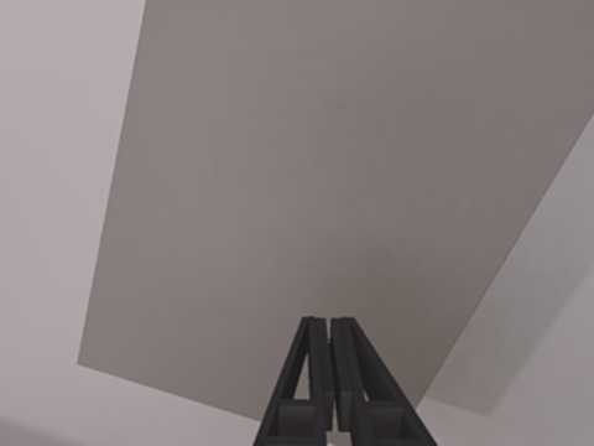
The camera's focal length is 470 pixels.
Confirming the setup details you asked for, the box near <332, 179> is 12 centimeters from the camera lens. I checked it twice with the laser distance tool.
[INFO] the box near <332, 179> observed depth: 12 centimeters.
